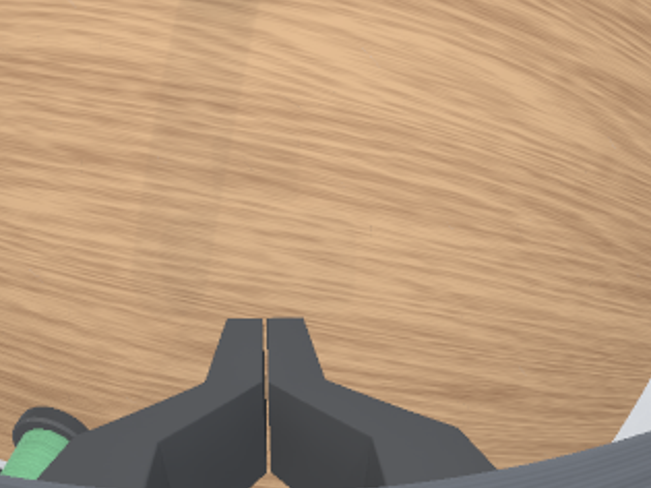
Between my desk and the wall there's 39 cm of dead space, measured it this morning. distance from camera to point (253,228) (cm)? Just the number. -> 34.5
